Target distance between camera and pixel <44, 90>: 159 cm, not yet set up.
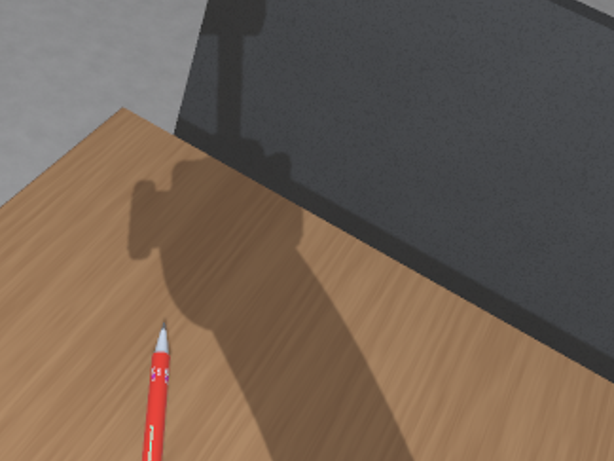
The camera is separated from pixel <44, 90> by 191 cm.
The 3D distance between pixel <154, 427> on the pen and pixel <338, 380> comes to 13 cm.
